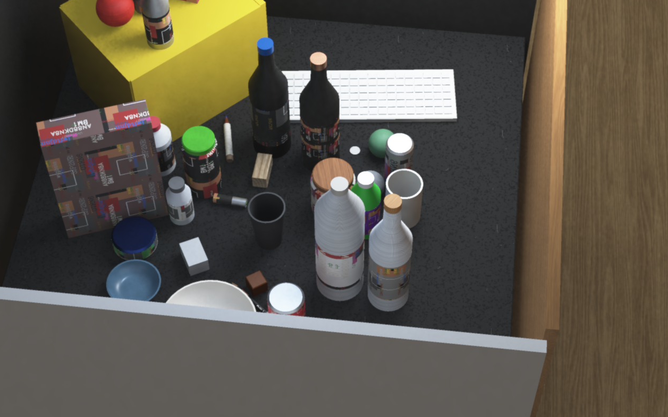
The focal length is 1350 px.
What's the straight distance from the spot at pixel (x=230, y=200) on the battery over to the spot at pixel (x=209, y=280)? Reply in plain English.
Straight-line distance, the spot at pixel (x=230, y=200) on the battery to the spot at pixel (x=209, y=280): 0.7 ft.

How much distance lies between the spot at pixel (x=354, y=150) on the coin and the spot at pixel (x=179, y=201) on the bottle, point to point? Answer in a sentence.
The vector from the spot at pixel (x=354, y=150) on the coin to the spot at pixel (x=179, y=201) on the bottle has a length of 1.3 ft.

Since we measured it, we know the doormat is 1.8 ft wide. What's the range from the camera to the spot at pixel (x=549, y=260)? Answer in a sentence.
The camera sees the spot at pixel (x=549, y=260) at a depth of 6.8 ft.

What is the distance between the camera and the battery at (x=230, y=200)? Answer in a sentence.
Measured from the camera, the battery at (x=230, y=200) is 8.6 ft away.

